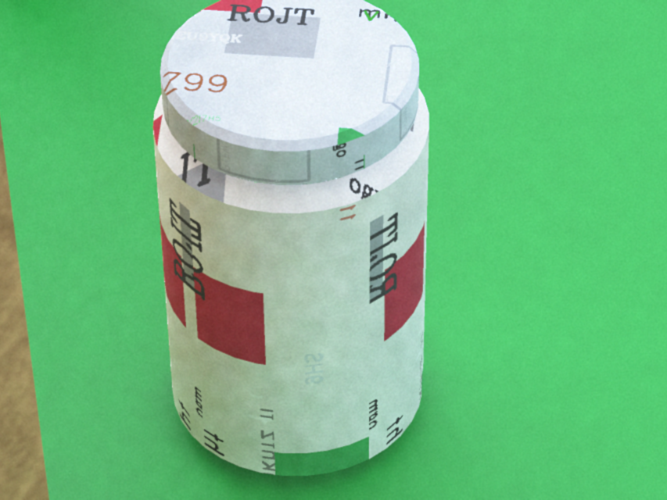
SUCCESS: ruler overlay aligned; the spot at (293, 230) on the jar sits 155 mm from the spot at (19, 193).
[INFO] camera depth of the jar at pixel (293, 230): 541 mm
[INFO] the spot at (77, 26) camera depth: 728 mm
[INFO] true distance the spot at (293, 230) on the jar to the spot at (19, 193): 155 mm
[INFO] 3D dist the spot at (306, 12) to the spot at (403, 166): 43 mm
